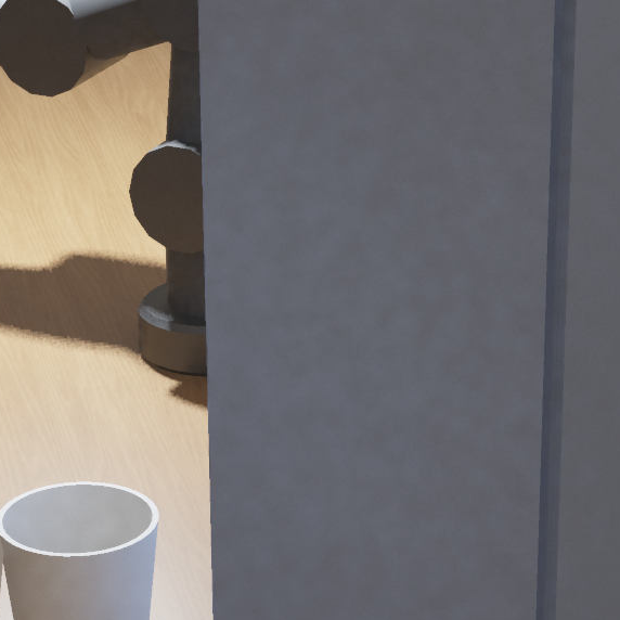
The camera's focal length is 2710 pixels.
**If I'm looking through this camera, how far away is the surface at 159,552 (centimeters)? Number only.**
151.9

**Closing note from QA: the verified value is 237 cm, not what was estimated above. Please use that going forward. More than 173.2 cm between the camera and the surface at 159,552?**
Yes

